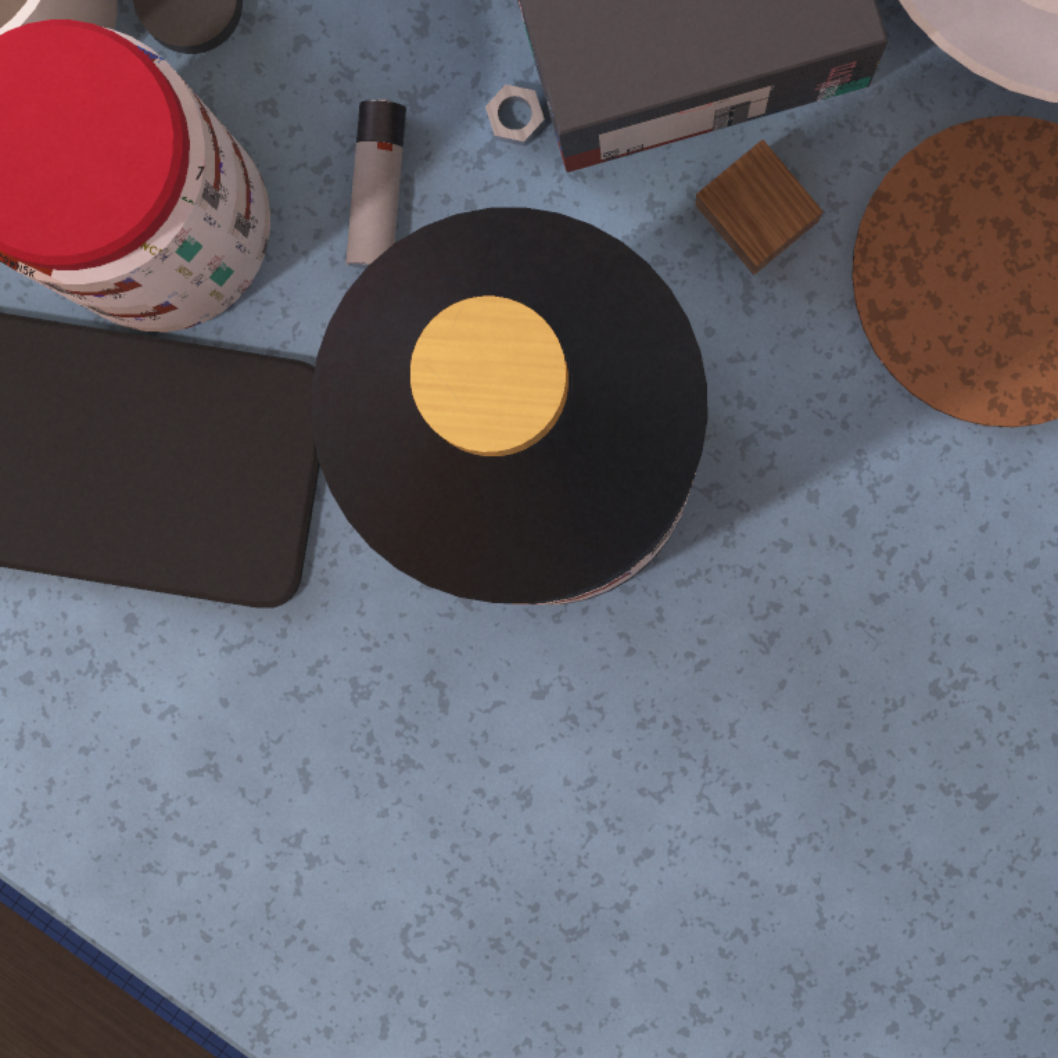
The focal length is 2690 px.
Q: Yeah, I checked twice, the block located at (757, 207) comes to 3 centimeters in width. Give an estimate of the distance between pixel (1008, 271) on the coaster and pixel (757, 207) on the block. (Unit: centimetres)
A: Between pixel (1008, 271) on the coaster and pixel (757, 207) on the block, the distance is 9 centimeters.
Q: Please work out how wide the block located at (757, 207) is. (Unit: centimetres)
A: Width-wise, the block located at (757, 207) comes in at 3 centimeters.
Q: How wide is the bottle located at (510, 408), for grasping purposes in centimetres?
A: For the bottle located at (510, 408), the width is 9 centimeters.
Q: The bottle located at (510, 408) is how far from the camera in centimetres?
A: The camera depth at the bottle located at (510, 408) is 55 centimeters.
